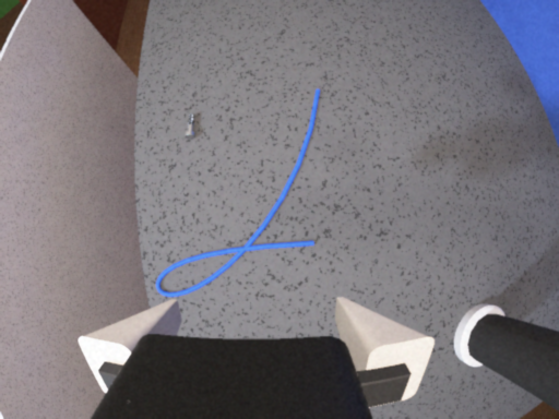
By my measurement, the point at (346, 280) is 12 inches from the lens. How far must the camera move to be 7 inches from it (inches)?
5 inches
